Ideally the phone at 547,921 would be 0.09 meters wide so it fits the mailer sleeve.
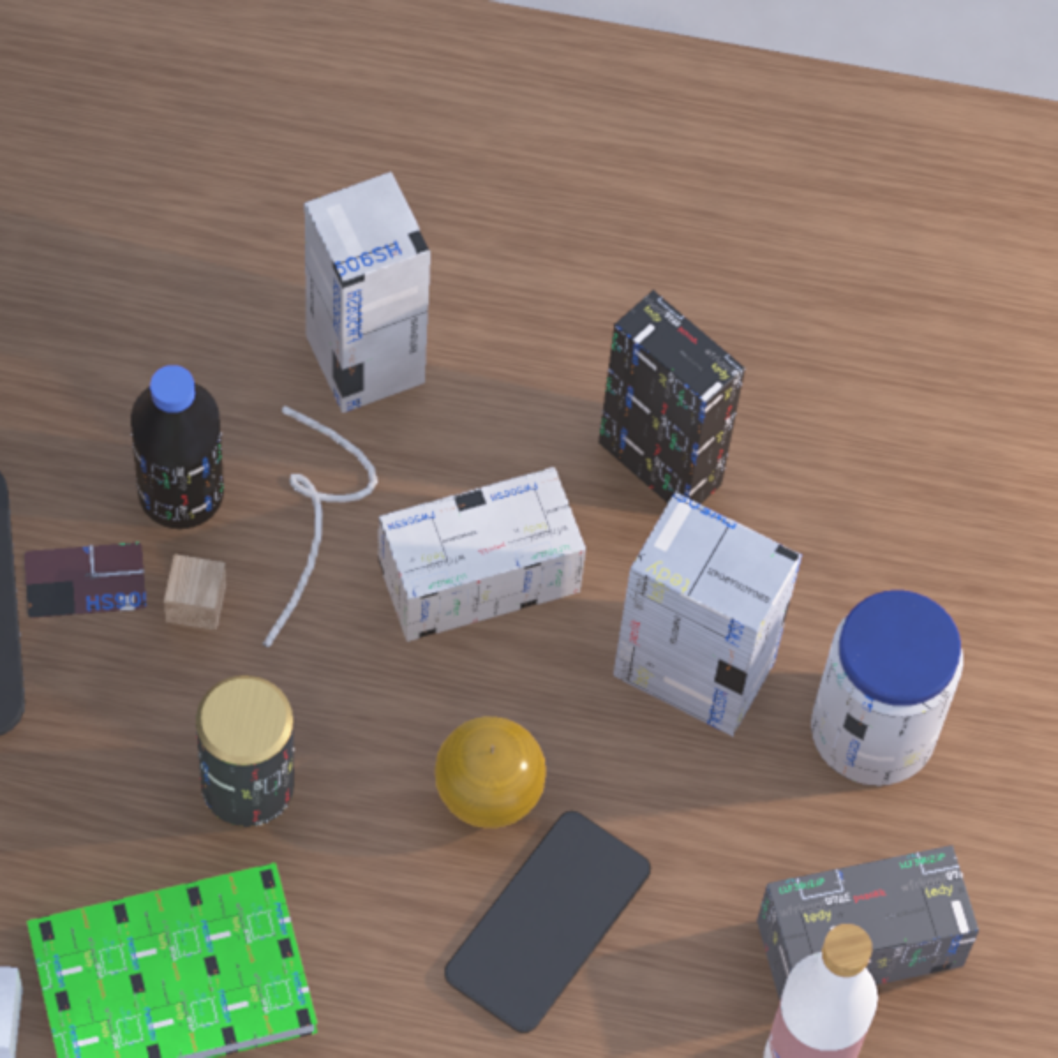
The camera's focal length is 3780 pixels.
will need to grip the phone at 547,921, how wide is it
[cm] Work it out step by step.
Depth: about 262.8 cm
Edges: (505, 889), (589, 952)
Apparent size = sqrt((589 - 505)^2 + (952 - 889)^2) = 105 px
Actual size = depth * apparent size / focal length = 262.8 * 105 / 3780 = 7.3 cm
